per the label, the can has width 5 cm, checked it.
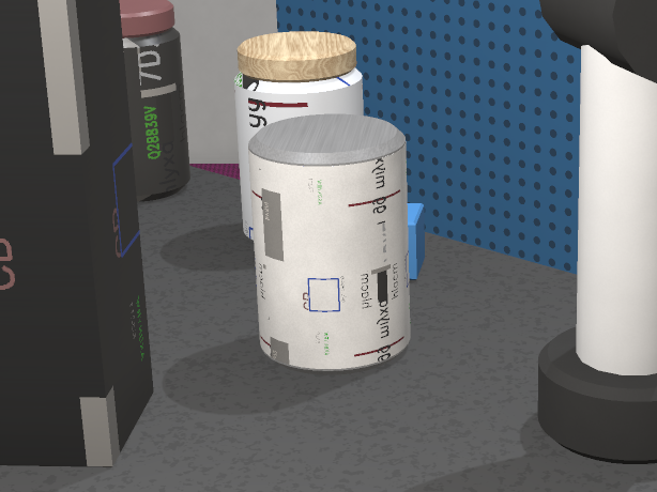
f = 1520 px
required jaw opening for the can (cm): 5
